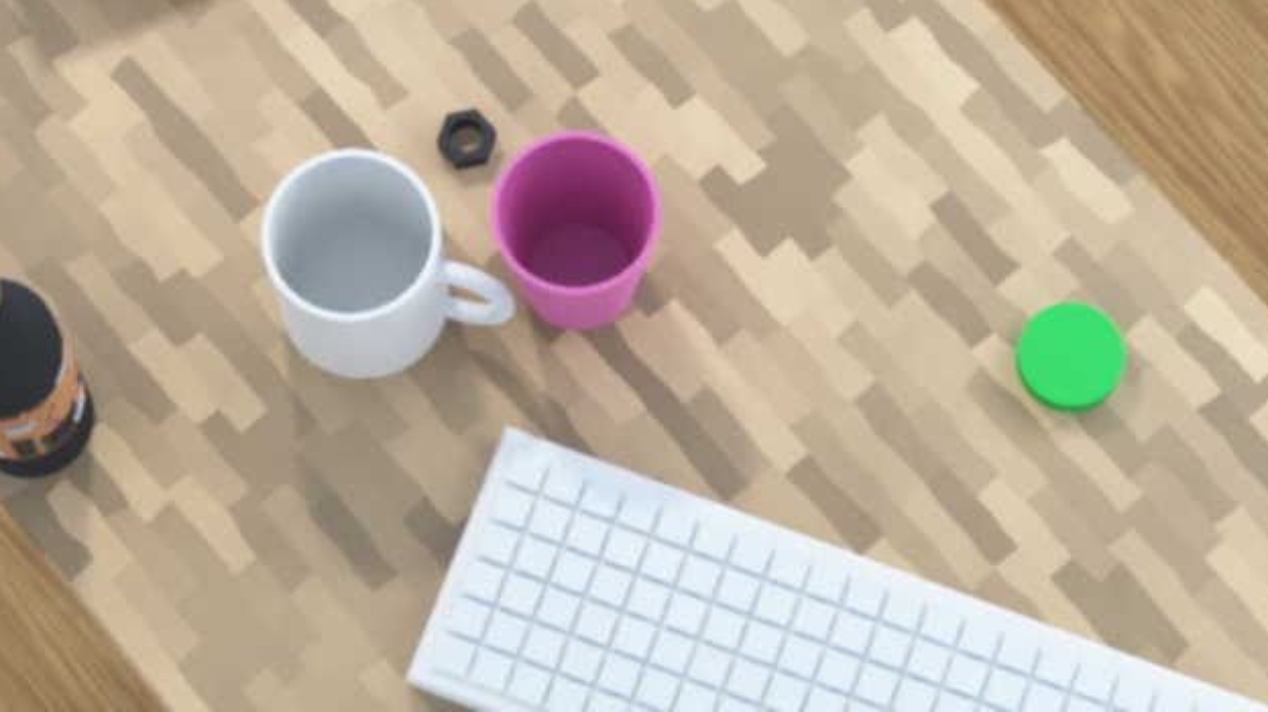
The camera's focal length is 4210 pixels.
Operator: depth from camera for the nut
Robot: 2.08m
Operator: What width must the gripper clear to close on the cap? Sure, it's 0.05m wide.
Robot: 0.05m
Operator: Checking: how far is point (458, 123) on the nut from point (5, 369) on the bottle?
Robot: 0.29m
